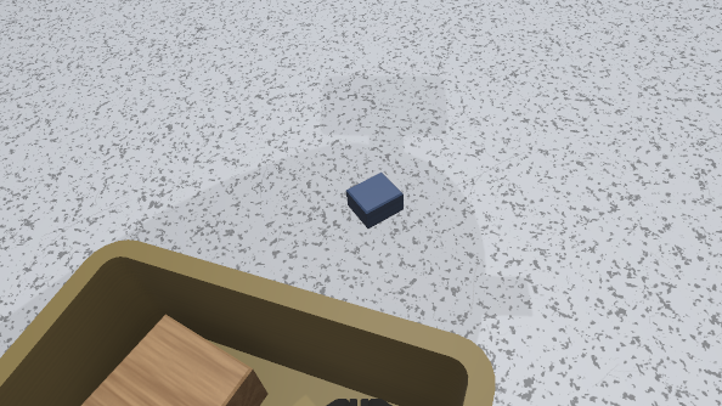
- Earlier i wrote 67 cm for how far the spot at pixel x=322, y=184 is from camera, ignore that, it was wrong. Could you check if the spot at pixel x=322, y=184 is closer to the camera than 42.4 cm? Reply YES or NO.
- YES
